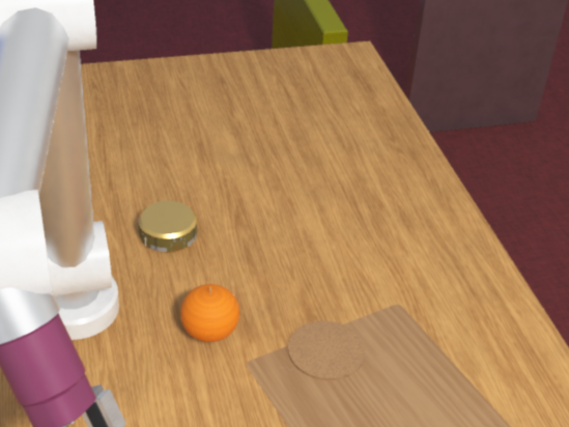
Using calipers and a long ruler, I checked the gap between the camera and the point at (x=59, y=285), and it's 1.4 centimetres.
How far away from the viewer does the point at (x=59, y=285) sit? It looks closer to 116.4 centimetres, so I'd double-check that 1.4 centimetres.
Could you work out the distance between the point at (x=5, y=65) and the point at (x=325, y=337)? 59.3 centimetres
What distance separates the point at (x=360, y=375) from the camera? 119.3 centimetres
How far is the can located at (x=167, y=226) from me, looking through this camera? 134.7 centimetres
